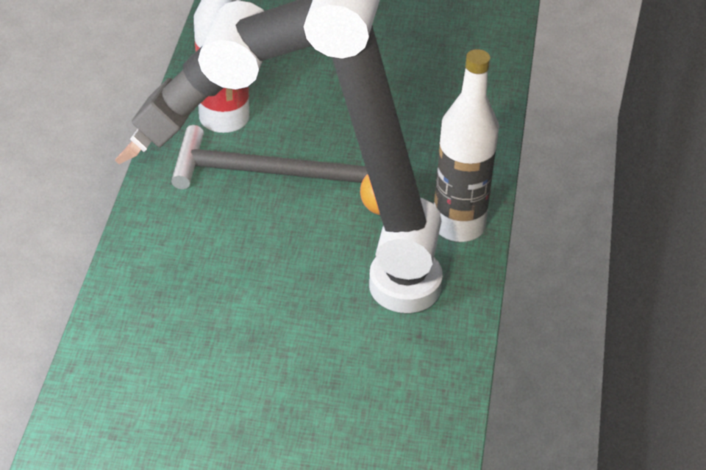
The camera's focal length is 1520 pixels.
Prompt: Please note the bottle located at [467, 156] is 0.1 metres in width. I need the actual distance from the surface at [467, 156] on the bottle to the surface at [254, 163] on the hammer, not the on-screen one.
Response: In the real scene, the surface at [467, 156] on the bottle and the surface at [254, 163] on the hammer are separated by 0.47 metres, point to point.

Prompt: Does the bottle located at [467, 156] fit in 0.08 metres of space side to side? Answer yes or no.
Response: no

